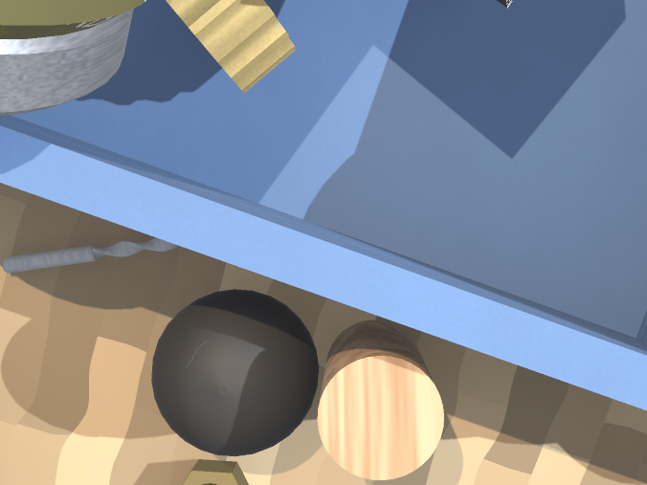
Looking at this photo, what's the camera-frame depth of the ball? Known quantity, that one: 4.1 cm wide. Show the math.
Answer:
Real size ~ 4.1 cm (from the question)
Edges: (175, 432), (294, 313)
Size in pixels = sqrt((294 - 175)**2 + (432 - 313)**2) = 168 px
Focal length ~ 790 px
Depth = focal length * real size / size in pixels = 790 * 4.1 / 168 = 19.3 cm
